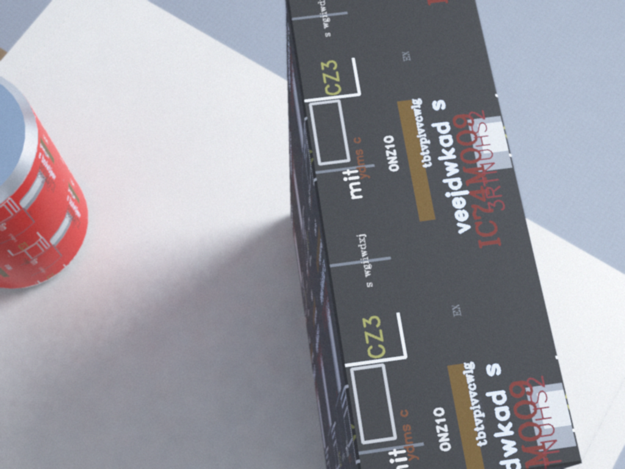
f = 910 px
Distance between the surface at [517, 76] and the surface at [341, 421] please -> 1656 mm
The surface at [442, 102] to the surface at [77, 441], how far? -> 275 mm
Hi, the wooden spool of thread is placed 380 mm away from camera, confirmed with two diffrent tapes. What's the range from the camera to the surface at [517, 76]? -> 1852 mm
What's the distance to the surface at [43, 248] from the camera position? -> 446 mm
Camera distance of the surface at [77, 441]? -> 457 mm
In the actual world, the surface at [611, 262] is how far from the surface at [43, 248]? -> 1458 mm
